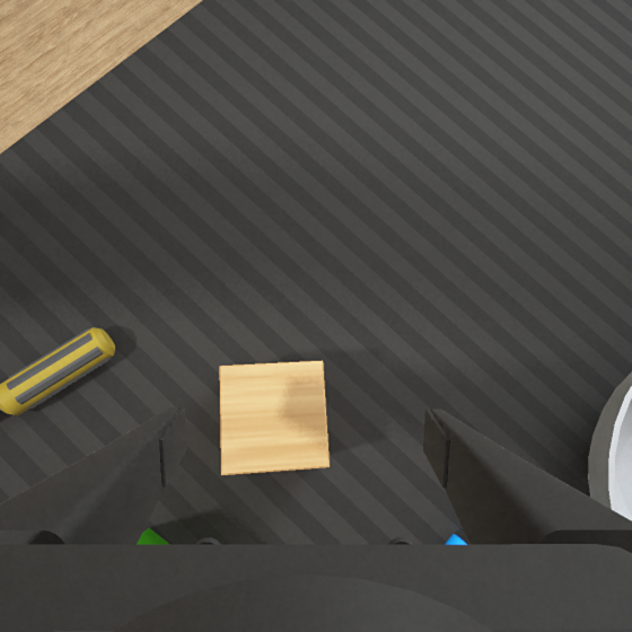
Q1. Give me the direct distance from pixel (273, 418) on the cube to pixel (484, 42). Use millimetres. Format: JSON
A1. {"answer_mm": 317}

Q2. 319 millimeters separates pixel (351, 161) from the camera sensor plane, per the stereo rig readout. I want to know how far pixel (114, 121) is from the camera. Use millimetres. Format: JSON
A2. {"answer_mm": 309}

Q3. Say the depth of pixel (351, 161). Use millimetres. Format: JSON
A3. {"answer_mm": 319}

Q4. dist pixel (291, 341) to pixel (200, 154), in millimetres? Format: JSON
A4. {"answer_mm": 144}

